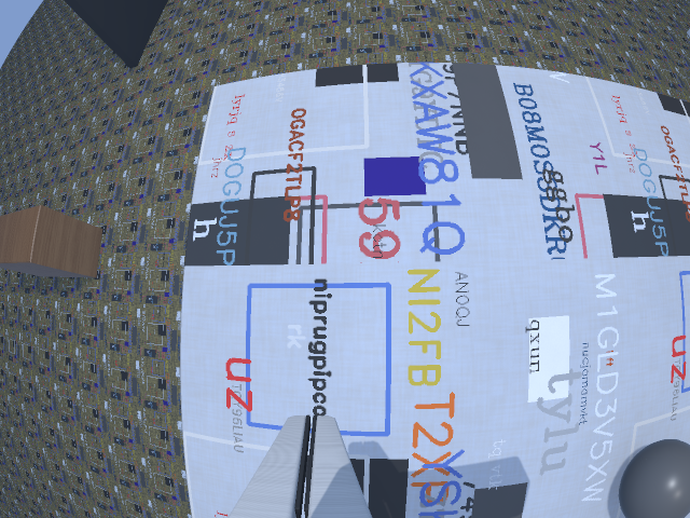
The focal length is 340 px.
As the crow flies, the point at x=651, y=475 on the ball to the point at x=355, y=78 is 300 millimetres.
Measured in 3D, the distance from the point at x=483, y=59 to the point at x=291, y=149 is 1297 millimetres.
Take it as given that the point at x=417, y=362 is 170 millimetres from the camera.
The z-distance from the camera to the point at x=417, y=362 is 170 millimetres.
